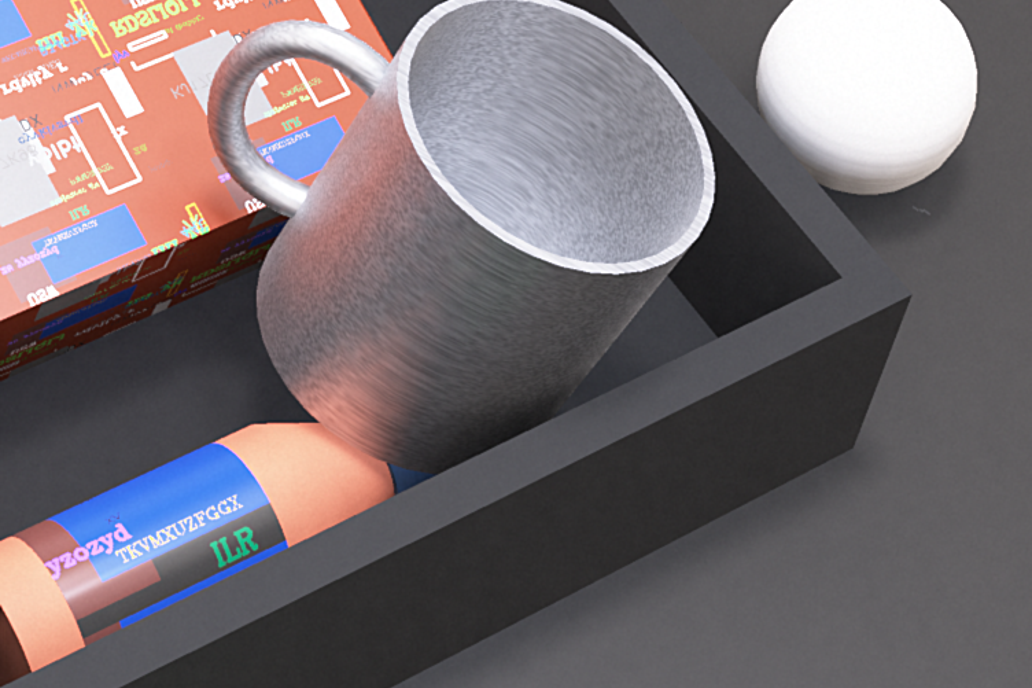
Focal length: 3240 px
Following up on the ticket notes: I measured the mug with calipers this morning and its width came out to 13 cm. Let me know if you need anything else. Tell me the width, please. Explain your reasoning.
Actual size = 13.0 cm (given)
So the width is 13.0 cm.
